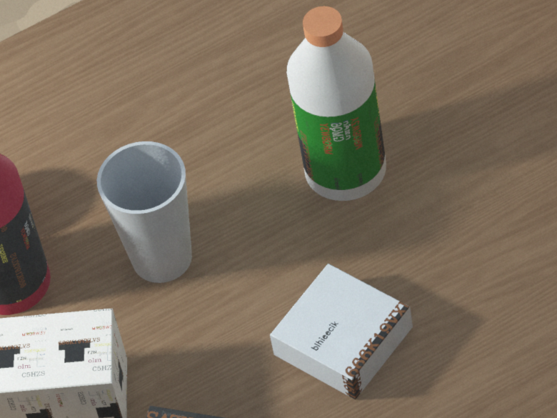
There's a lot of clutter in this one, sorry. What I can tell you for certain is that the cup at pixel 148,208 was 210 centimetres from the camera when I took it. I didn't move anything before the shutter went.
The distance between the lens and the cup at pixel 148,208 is 210 centimetres.
